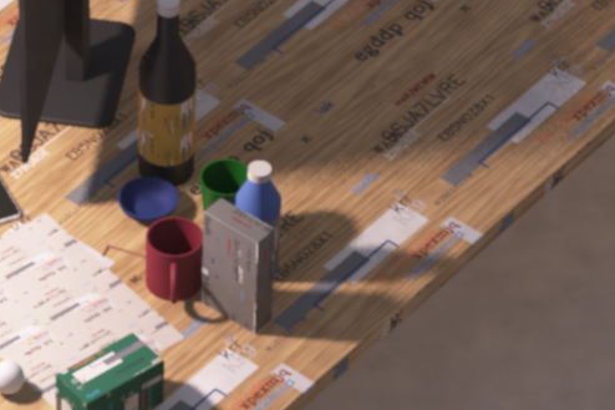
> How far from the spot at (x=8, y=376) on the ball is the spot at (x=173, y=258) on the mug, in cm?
28cm
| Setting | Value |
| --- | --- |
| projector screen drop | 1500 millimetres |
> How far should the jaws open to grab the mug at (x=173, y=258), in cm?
7cm
